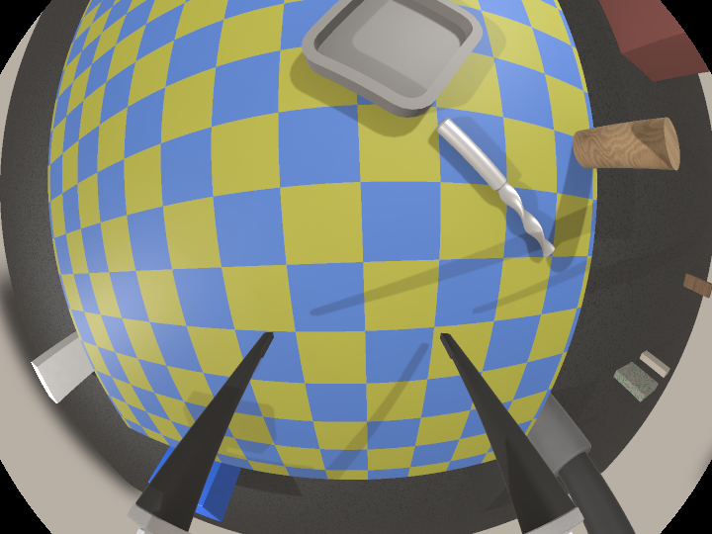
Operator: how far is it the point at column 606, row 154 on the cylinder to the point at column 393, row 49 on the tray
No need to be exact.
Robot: 15 centimetres
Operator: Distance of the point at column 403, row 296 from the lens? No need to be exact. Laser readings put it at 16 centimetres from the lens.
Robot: 16 centimetres
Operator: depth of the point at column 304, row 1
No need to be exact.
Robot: 10 centimetres
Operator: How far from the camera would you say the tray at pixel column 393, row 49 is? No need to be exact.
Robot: 11 centimetres
